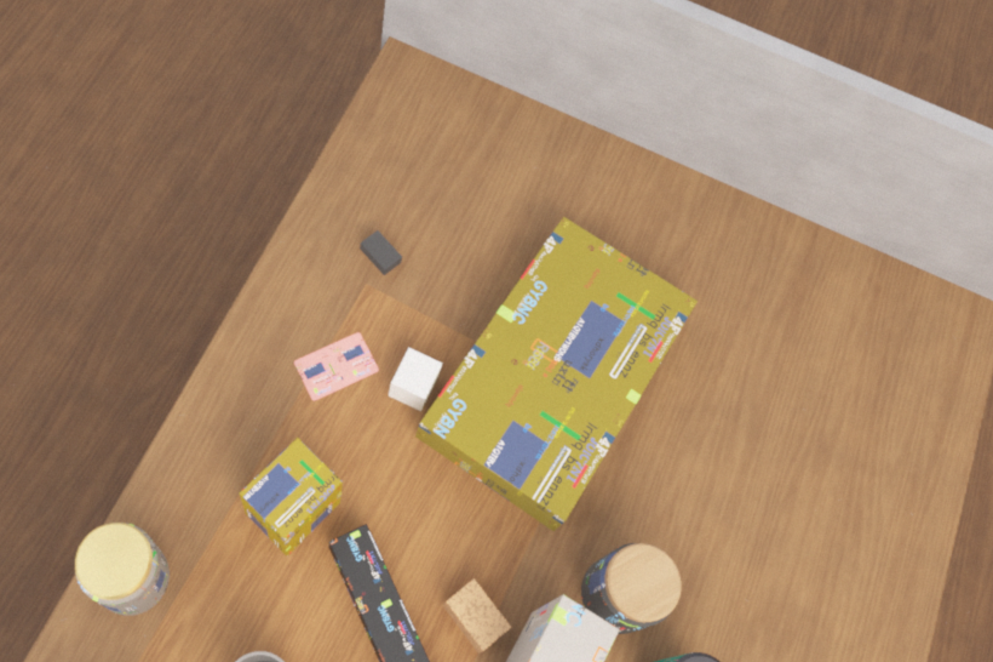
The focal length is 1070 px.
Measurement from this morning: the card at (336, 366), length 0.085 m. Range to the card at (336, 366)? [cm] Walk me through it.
Actual size ~ 8.5 cm, as given
Edge pixels: (303, 381), (368, 351)
Size in the image = sqrt((368 - 303)**2 + (381 - 351)**2) = 72 px
Distance from the camera = focal length * actual size / size in the image = 1070 * 8.5 / 72 = 126.3 cm
